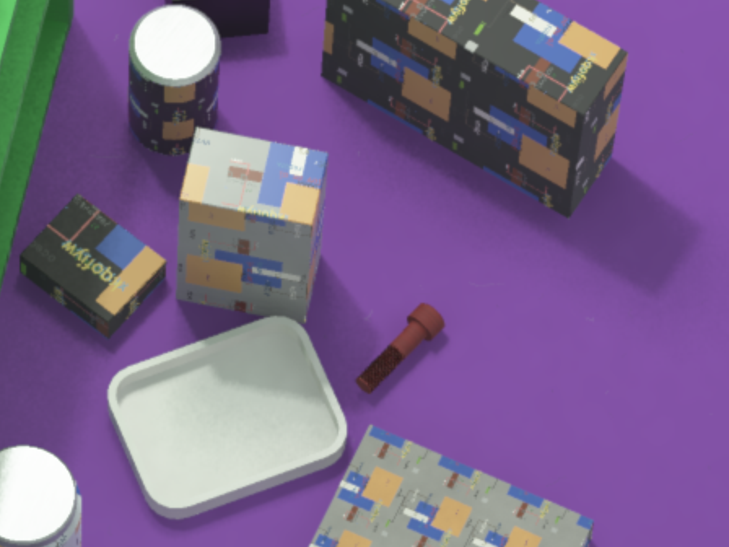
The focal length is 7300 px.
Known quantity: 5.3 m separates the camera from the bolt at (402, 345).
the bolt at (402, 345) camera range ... 5.3 m
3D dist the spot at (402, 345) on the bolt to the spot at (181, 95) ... 0.24 m
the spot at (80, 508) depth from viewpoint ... 5.15 m
